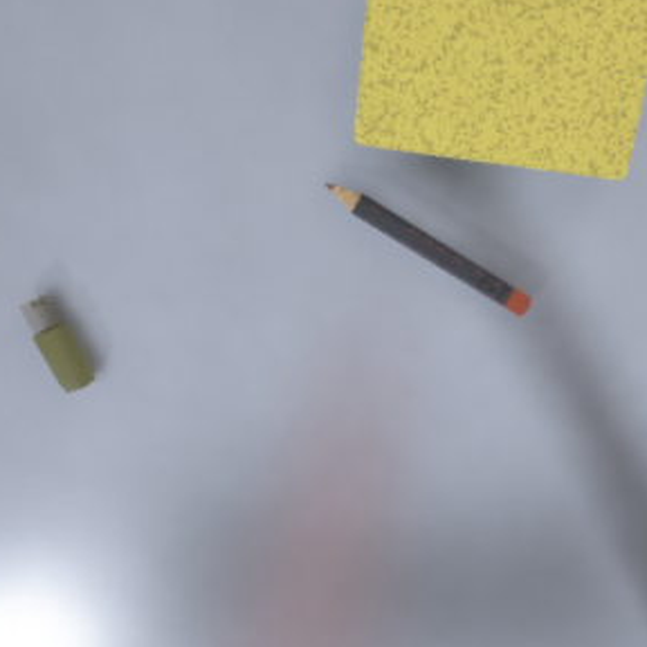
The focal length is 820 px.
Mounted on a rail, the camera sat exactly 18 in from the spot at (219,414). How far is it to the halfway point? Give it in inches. 9 in
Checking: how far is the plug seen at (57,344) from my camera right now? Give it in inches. 17.3 in
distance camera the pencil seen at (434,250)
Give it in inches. 16 in
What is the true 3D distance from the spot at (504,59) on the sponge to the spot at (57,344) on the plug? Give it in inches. 10.1 in
